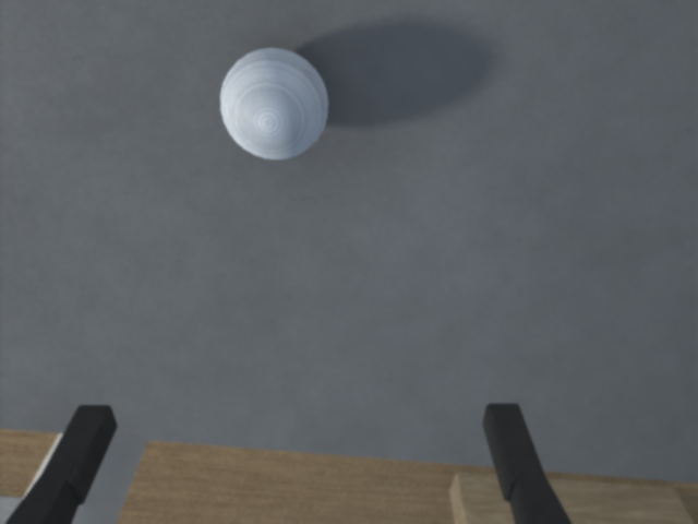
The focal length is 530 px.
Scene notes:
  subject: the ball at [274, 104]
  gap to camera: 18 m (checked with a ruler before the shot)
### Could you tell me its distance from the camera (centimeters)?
I think there's been a mix-up: it looks like 18.1cm, not 18 m.

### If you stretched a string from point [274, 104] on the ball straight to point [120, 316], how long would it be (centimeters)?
~16cm

